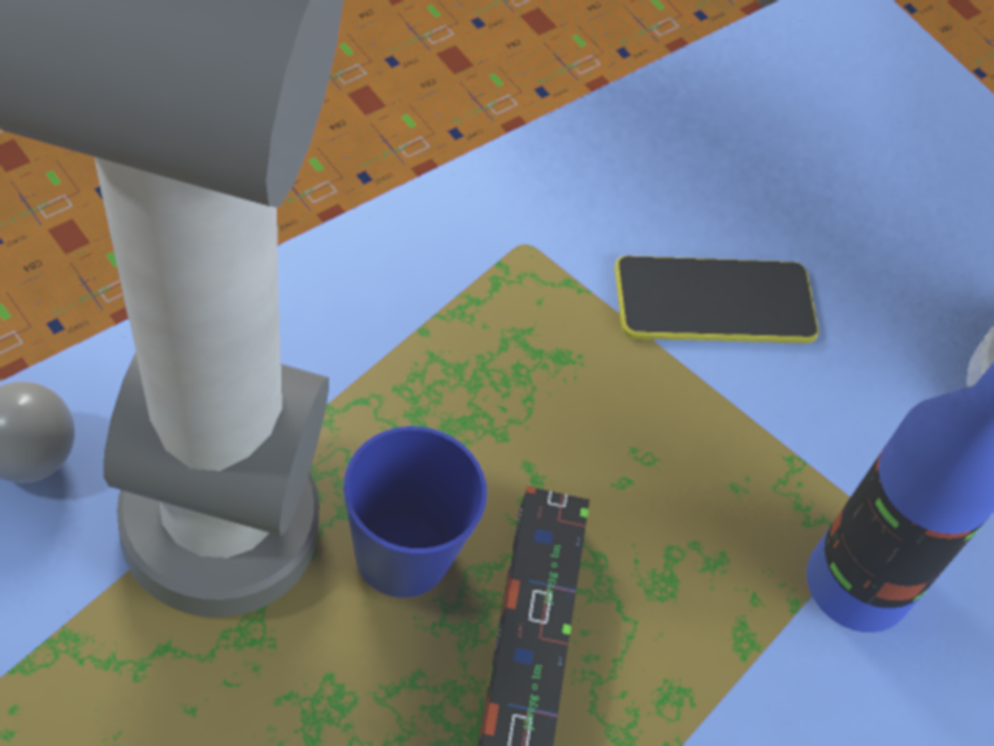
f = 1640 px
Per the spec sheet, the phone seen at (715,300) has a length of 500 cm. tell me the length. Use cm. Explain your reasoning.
500 cm can't be right, so I'll go by the picture.
Distance from the camera ≈ 124.5 cm
Opposite edges: (619, 296), (813, 302)
Size in the image = √((813 - 619)² + (302 - 296)²) = 194 px
Physical size = distance from the camera × size in the image / focal length = 124.5 × 194 / 1640 = 14.7 cm
